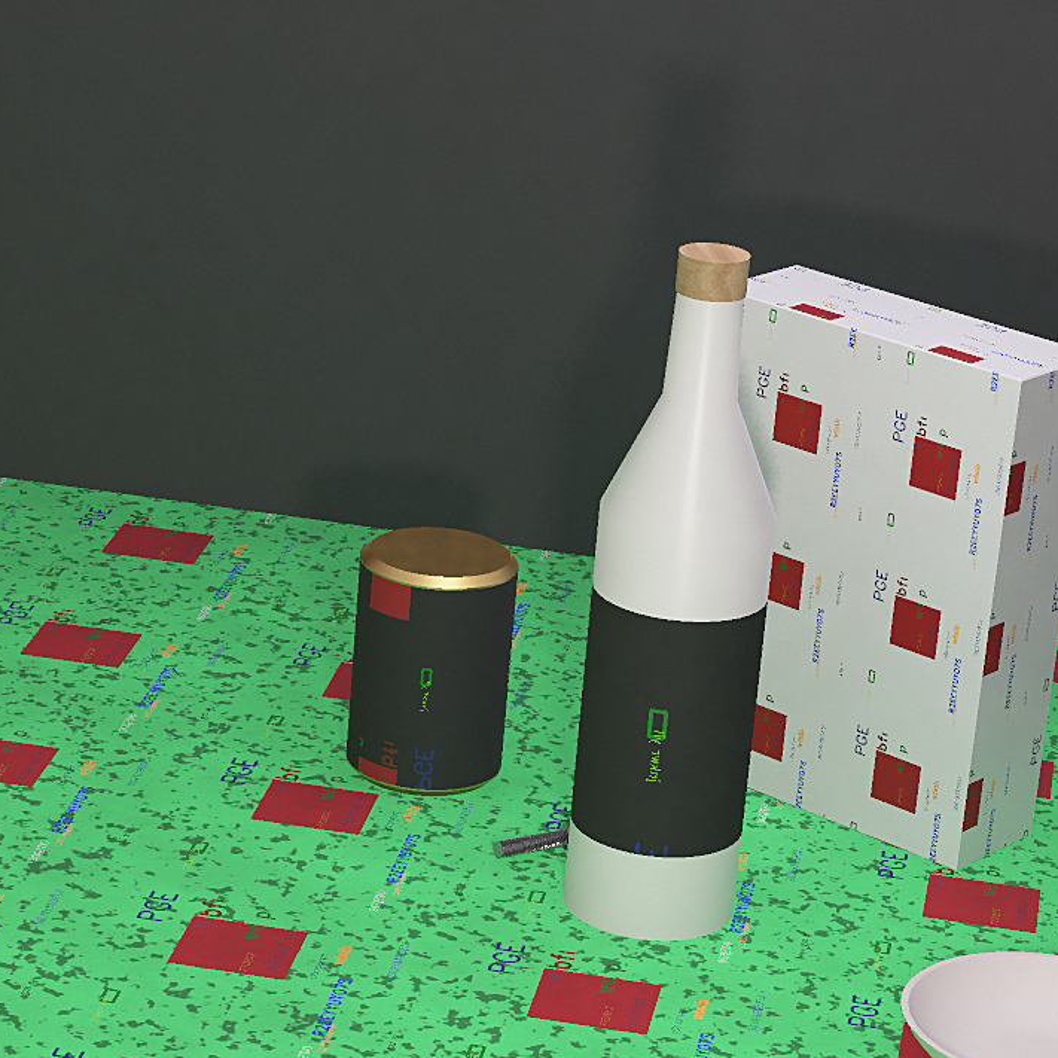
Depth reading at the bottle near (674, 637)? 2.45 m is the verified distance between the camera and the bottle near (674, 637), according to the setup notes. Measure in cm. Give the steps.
Distance = 245.0 cm (as stated)
So the depth is 245.0 cm.
